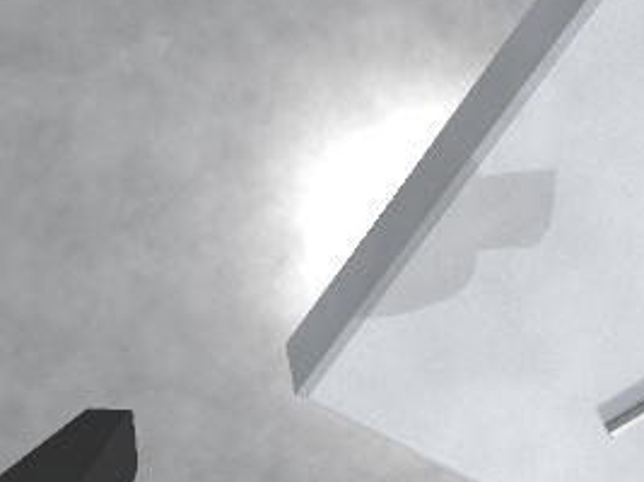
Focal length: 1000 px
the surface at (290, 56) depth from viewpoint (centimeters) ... 114.8
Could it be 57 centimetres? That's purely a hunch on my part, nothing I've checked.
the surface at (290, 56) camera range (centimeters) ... 114.8
